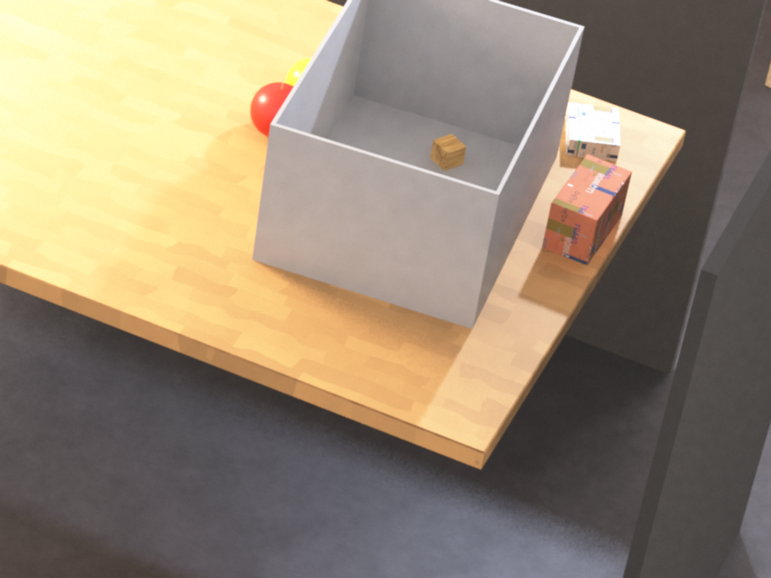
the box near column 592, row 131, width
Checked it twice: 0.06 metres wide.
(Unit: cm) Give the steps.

Actual size = 6.0 cm (as stated)
There's nothing to calculate: the width is 6.0 cm.
